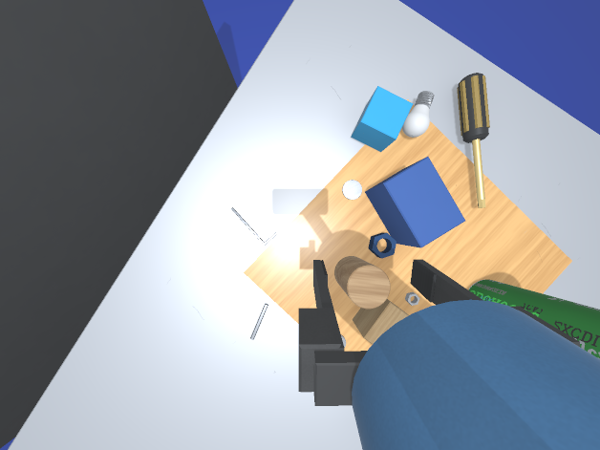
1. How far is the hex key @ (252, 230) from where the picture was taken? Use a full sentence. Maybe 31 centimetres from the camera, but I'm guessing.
Measured from the camera, the hex key @ (252, 230) is 25.8 centimetres away.
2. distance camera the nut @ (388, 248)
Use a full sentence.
The nut @ (388, 248) sits 25.6 centimetres from the camera.
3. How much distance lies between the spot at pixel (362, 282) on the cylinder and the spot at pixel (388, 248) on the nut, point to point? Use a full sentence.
The segment joining the spot at pixel (362, 282) on the cylinder and the spot at pixel (388, 248) on the nut has a length of 7.7 centimetres.
